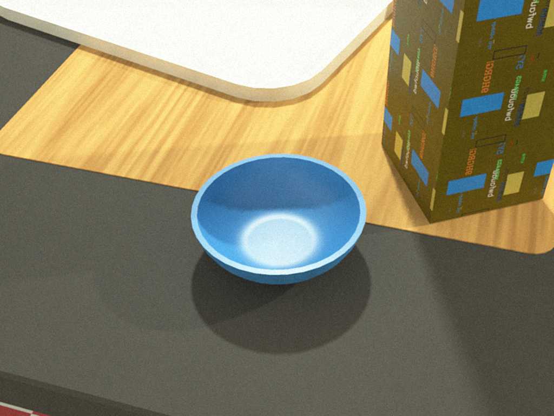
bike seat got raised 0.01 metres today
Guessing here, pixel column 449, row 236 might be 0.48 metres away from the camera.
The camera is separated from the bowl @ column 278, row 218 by 0.41 metres.
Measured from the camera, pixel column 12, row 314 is 0.37 metres away.
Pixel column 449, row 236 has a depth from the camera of 0.4 metres.
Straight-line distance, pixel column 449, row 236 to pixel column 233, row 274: 0.12 metres.
